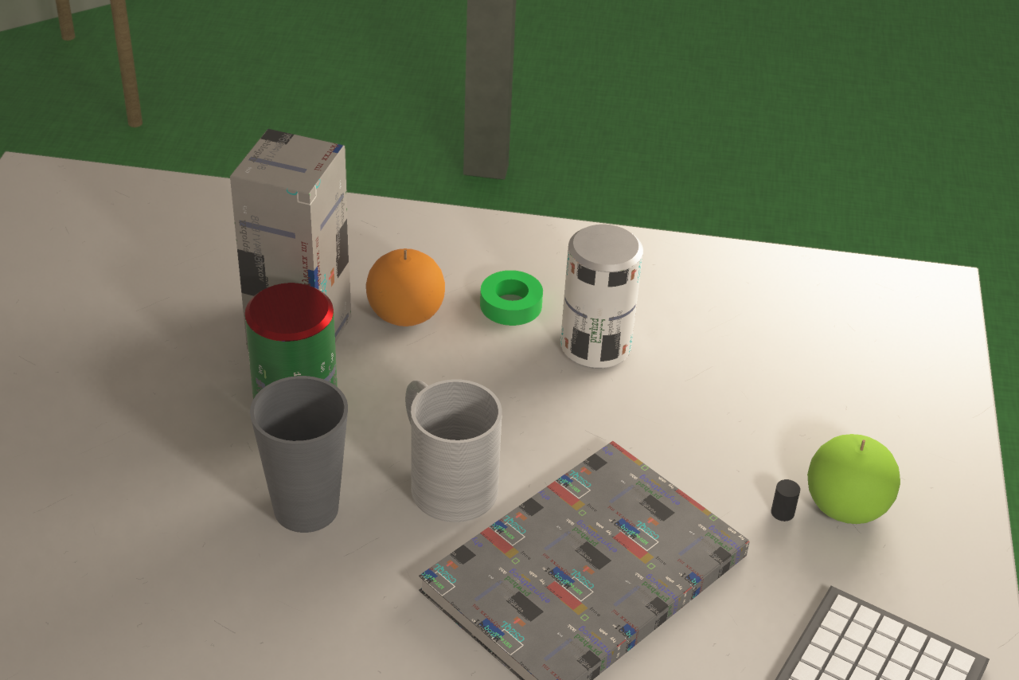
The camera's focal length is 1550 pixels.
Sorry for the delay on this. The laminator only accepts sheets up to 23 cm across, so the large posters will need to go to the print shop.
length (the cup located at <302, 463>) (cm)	12.9
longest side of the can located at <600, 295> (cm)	13.2
